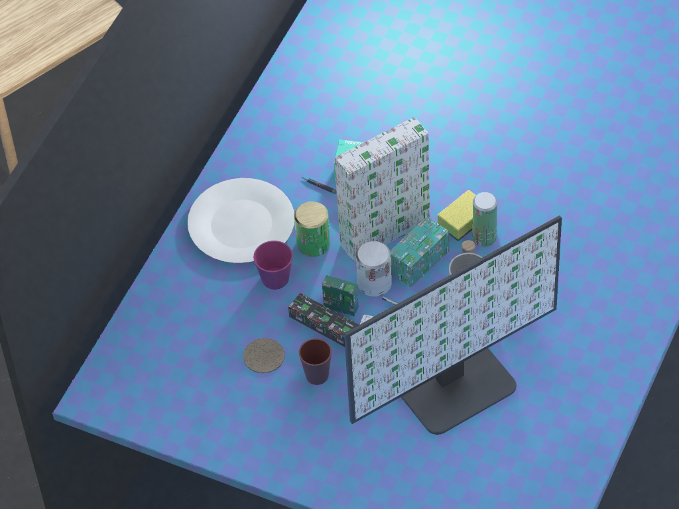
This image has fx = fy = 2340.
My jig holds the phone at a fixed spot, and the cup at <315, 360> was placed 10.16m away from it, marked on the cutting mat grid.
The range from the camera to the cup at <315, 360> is 10.16m.
